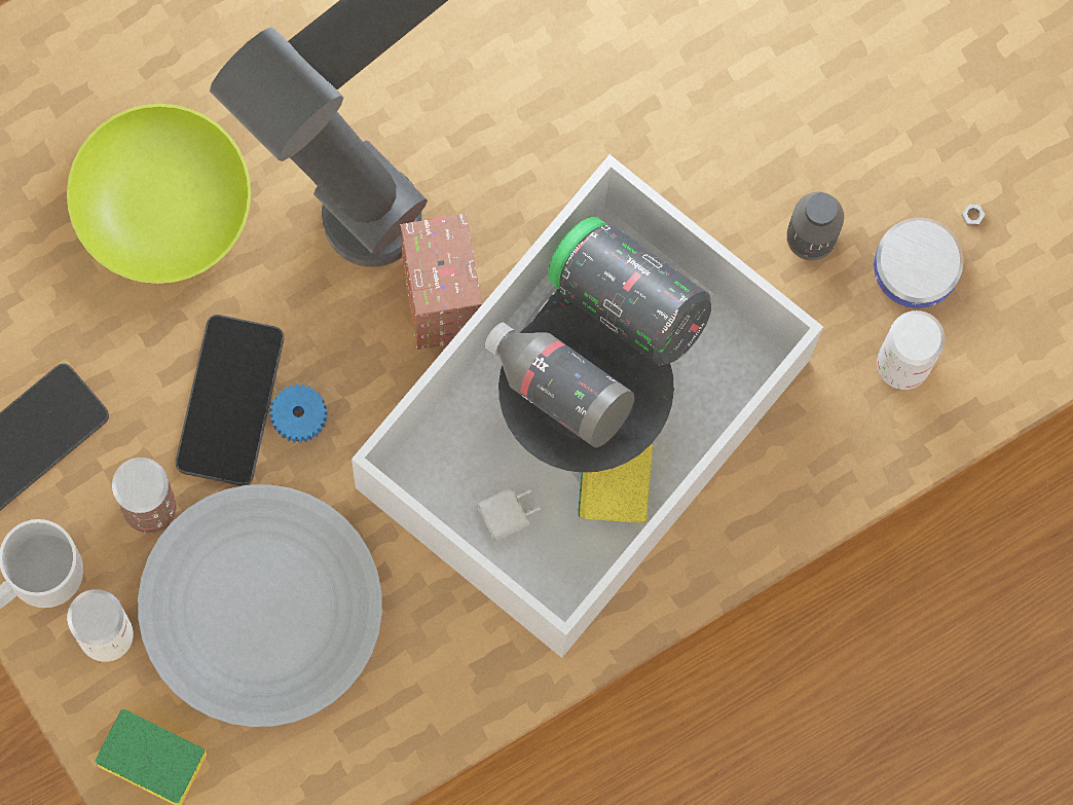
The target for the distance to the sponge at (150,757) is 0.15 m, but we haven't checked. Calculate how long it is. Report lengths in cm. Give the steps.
Distance ≈ 431.2 cm
Edge pixels: (108, 736), (193, 779)
Apparent size = √((193 − 108)² + (779 − 736)²) = 95 px
Focal length ≈ 4520 px
Actual size = distance × apparent size / focal length = 431.2 × 95 / 4520 = 9.1 cm
